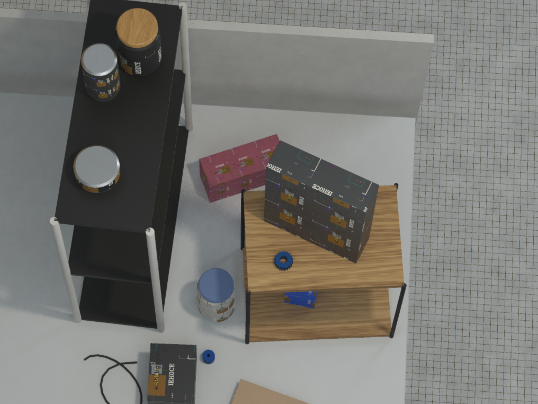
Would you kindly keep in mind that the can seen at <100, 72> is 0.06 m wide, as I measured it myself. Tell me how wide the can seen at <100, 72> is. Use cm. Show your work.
True size ≈ 6.0 cm (given)
No estimate is needed, so the answer is 6.0 cm.
